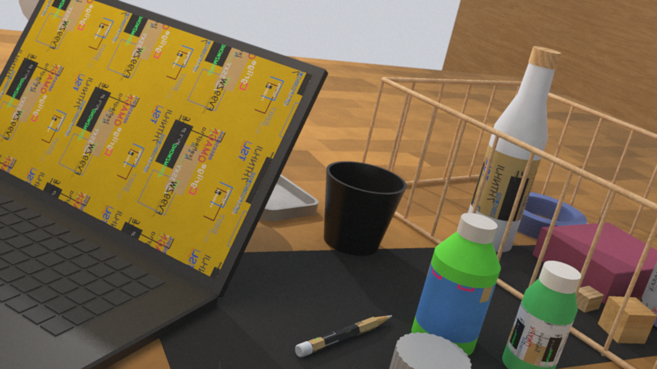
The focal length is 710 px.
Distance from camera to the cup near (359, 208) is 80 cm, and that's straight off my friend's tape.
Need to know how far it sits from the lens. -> 80 cm.
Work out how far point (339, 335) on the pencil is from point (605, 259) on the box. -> 39.8 cm.
